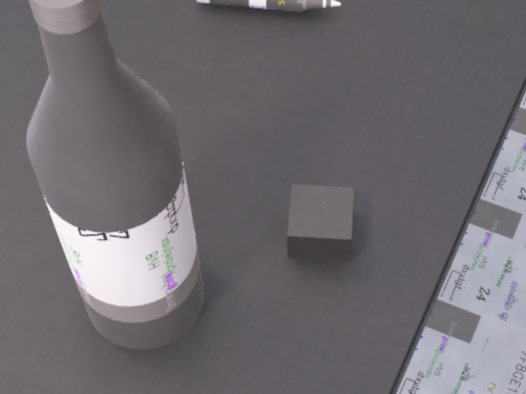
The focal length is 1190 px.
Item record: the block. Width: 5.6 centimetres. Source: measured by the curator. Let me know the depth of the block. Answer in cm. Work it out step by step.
Actual size ≈ 5.6 cm (as stated)
Opposite edges: (288, 220), (351, 224)
Apparent size = sqrt((351 - 288)^2 + (224 - 220)^2) = 63 px
Depth = focal length * actual size / apparent size = 1190 * 5.6 / 63 = 105.8 cm
